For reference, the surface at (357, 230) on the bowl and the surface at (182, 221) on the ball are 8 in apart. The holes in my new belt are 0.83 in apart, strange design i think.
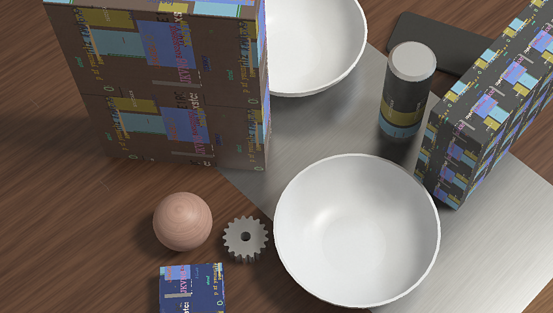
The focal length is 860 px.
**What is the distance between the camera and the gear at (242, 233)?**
approximately 39 in

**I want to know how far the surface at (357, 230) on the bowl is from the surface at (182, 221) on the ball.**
8 in

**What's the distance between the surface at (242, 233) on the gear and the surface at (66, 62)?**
approximately 14 in

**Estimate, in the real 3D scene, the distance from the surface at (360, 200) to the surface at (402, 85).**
approximately 6 in

